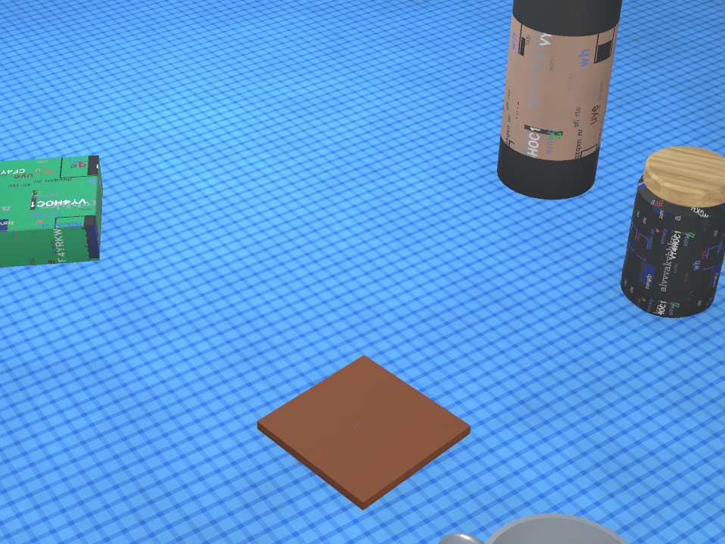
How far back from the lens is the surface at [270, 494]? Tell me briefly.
Around 78.1 centimeters.
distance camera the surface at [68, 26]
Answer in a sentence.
It's roughly 134.9 centimeters from the lens.
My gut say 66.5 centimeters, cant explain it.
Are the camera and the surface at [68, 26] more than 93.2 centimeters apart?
Yes.
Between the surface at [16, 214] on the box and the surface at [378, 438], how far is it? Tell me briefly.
Straight line: 36.9 centimeters.
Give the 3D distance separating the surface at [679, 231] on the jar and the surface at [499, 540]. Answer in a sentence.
My estimate is 35.9 centimeters.
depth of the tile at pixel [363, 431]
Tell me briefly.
About 82 centimeters.
